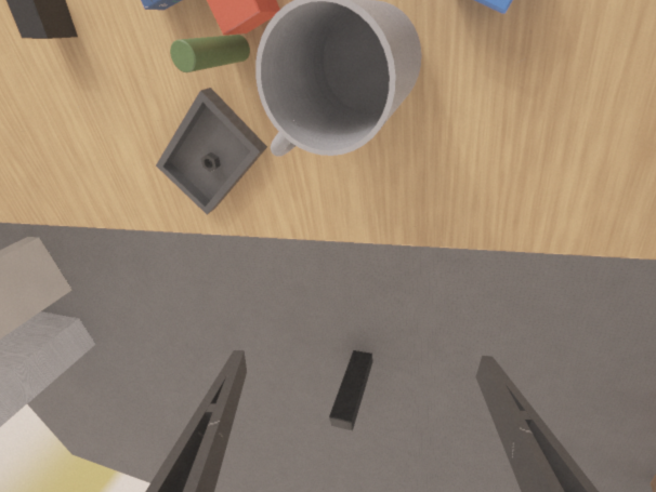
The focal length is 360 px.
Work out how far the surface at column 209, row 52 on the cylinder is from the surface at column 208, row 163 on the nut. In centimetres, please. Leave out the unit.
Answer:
13.3
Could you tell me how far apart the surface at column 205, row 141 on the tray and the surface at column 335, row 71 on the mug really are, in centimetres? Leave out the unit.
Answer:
15.4
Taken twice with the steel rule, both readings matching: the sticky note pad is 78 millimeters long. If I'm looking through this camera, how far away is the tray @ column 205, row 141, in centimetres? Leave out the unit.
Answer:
36.1
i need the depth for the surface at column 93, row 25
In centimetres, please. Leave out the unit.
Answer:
33.9
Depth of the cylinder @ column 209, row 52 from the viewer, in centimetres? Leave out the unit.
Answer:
25.5
